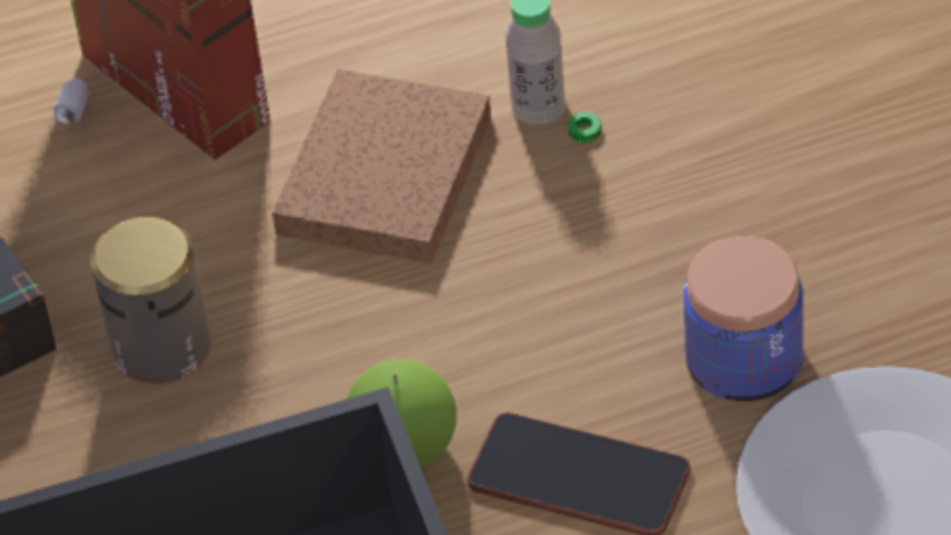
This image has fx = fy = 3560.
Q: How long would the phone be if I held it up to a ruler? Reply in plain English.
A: 15 cm, roughly.
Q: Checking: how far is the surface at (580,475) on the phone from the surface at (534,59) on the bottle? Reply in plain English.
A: That's roughly 36 cm.
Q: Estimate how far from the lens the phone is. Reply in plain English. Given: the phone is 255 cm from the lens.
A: You said it's 255 cm.
